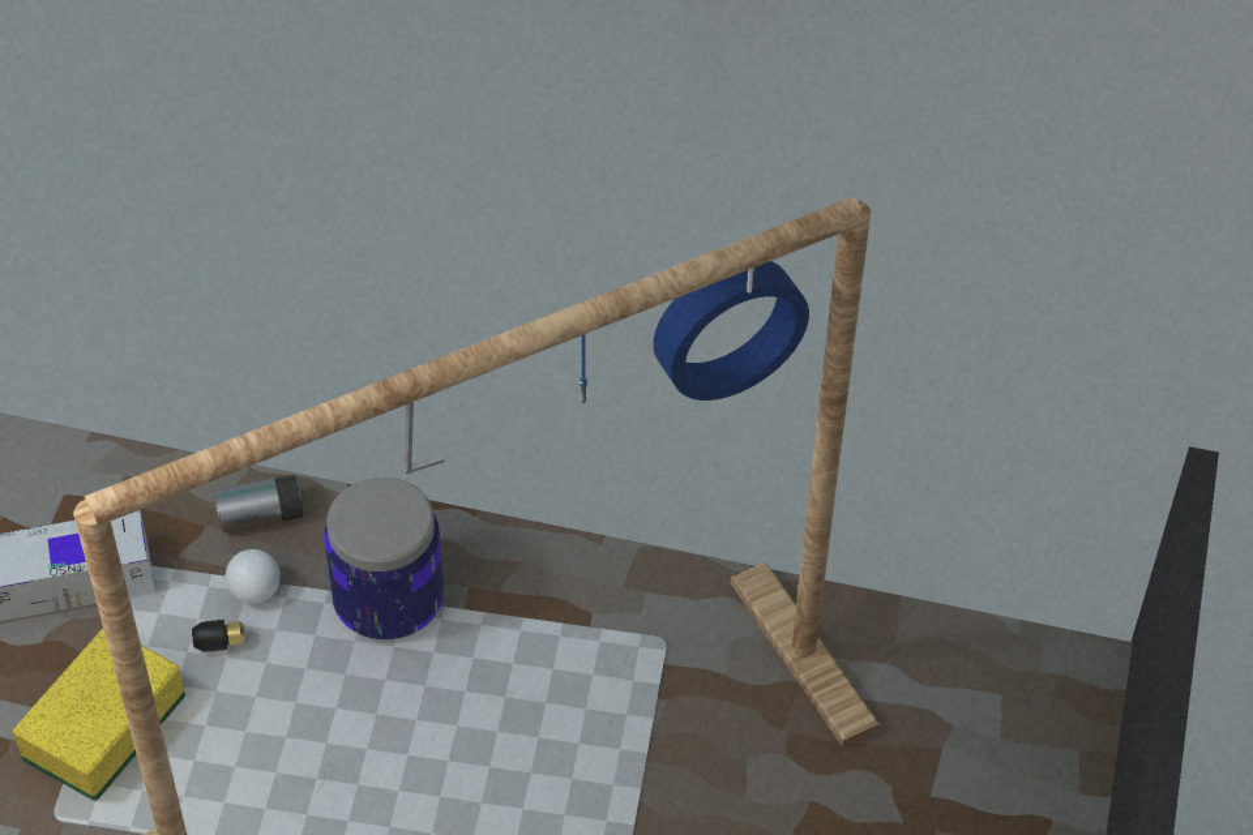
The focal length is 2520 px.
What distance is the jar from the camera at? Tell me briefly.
Looks like 1.76 meters.
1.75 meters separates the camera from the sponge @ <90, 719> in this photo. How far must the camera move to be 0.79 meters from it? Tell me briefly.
It works out to 0.96 meters.
